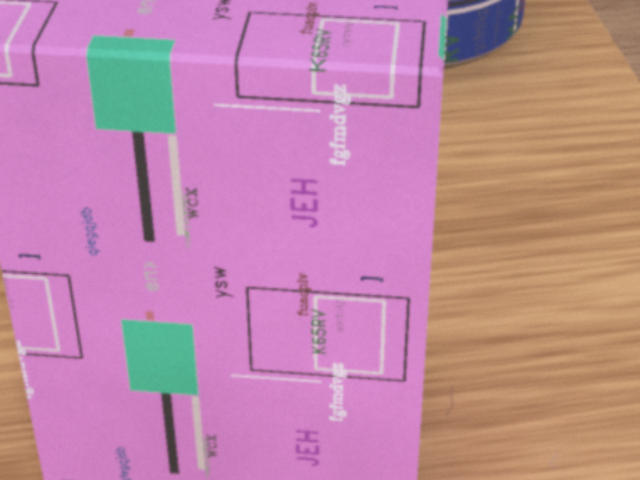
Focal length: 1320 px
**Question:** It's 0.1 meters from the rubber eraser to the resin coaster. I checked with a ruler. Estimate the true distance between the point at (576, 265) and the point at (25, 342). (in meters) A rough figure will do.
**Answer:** 0.21 meters

